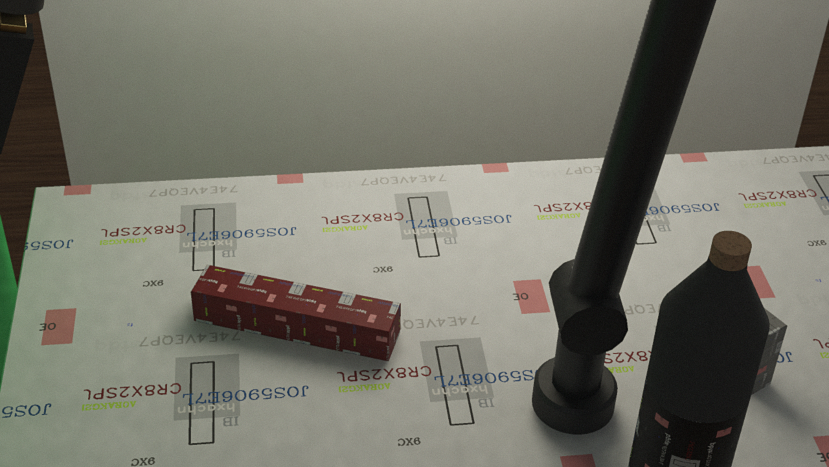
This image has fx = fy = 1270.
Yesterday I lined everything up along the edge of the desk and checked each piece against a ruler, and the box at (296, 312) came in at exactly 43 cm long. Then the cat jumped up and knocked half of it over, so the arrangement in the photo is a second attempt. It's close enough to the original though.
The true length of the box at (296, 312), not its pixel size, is 43 cm.
